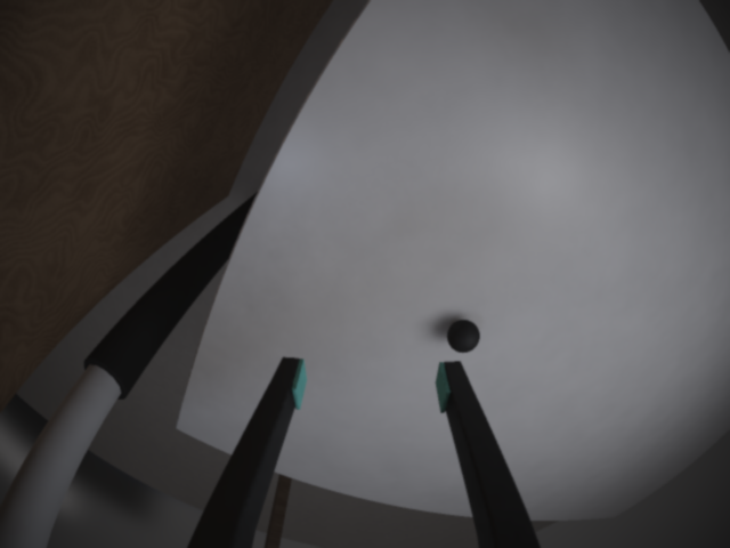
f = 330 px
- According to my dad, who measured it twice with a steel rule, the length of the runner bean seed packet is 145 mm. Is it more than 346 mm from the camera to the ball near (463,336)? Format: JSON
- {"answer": false}
